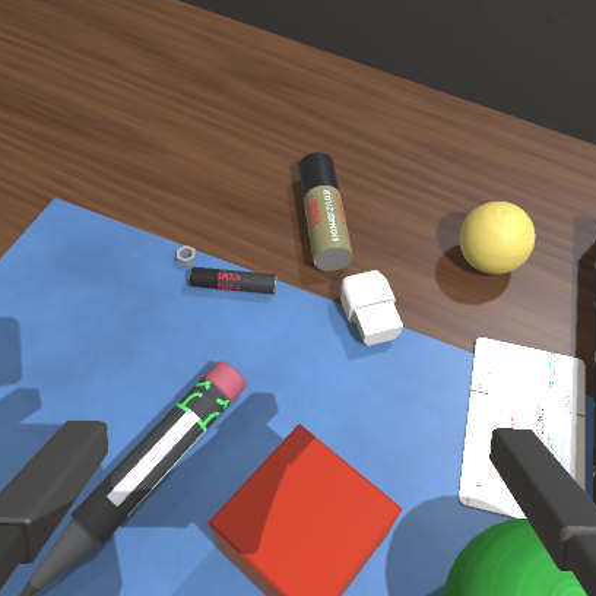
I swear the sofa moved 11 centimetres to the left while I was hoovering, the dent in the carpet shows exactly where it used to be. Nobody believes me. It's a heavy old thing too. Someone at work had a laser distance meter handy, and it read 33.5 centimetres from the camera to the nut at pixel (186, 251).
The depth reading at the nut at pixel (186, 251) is 33.5 centimetres.
